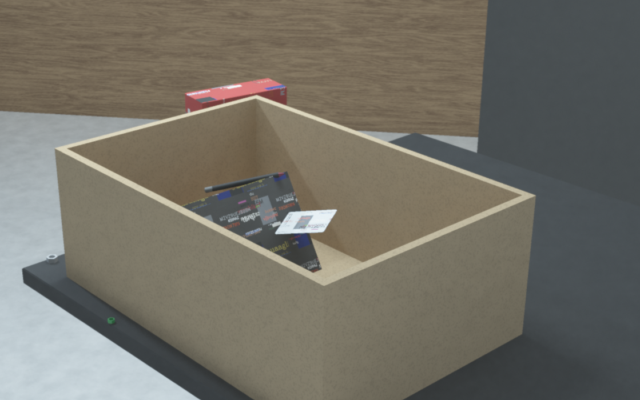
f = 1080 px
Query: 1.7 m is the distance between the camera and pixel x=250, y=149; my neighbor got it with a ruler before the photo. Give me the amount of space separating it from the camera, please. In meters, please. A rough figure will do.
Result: 1.7 m
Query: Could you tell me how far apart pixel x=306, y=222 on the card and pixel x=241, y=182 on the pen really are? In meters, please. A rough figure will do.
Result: 0.1 m
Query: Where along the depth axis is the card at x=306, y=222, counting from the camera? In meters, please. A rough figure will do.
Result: 1.4 m
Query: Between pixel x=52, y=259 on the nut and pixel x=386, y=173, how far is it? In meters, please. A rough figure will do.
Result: 0.5 m
